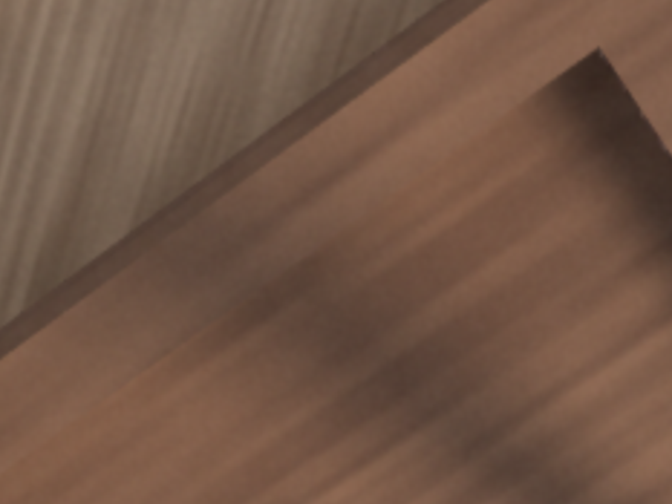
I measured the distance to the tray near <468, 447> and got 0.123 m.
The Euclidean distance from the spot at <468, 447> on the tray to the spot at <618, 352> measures 0.017 m.
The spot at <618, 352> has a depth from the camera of 0.119 m.
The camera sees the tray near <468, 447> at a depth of 0.123 m.
